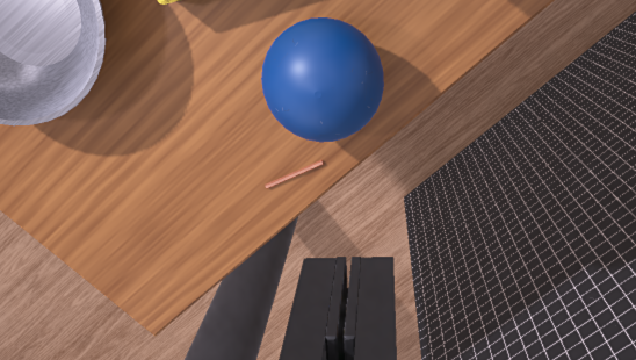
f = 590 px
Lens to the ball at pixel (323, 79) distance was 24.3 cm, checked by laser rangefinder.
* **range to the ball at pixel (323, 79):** 24.3 cm.
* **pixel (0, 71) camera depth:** 30.3 cm.
